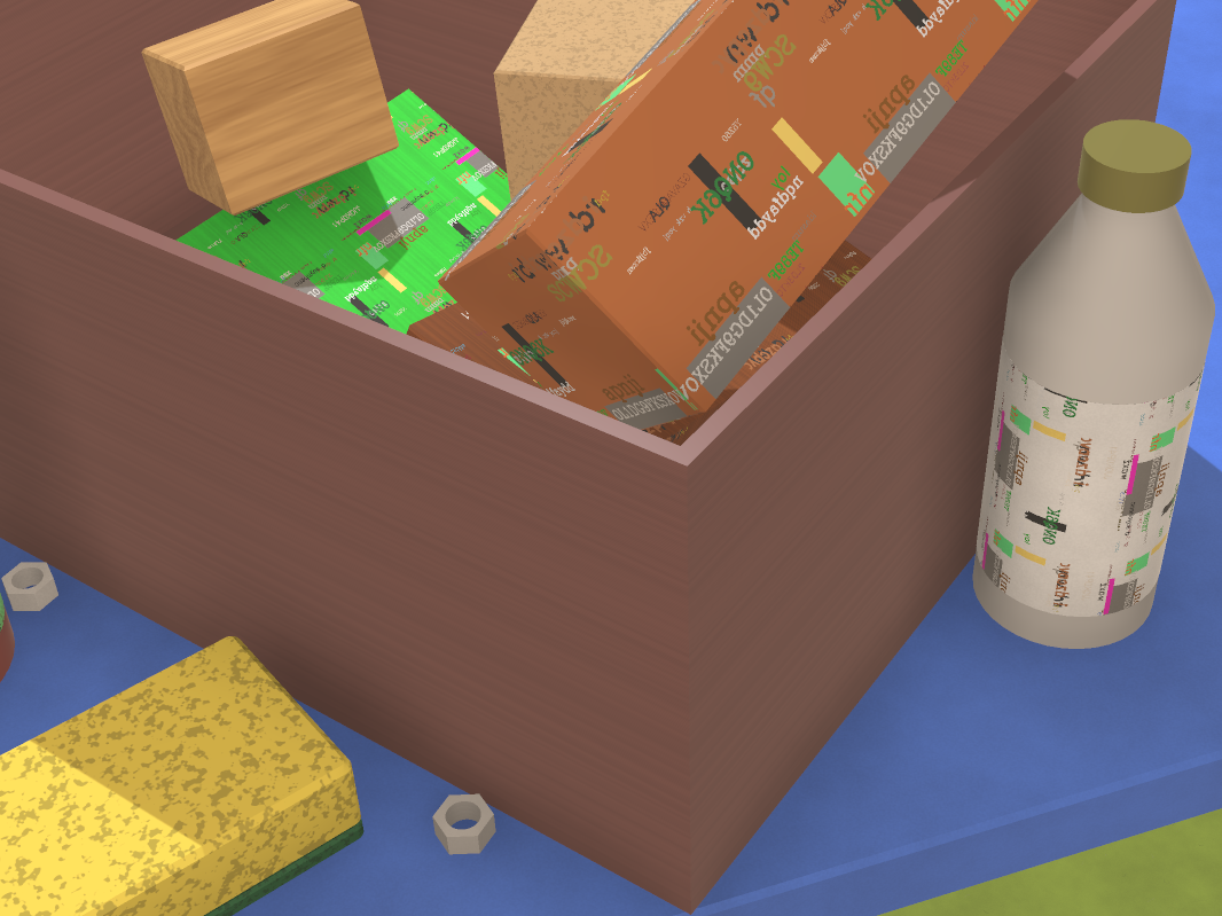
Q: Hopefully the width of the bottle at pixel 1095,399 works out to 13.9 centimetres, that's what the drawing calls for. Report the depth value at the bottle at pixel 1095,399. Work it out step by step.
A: Real span ≈ 5.9 cm
Opposite edges: (1000, 363), (1195, 403)
Span in pixels = √((1195 − 1000)² + (403 − 363)²) = 199 px
Focal length ≈ 1840 px
Depth = focal length × real span ÷ span in pixels = 1840 × 5.9 ÷ 199 = 54.6 cm
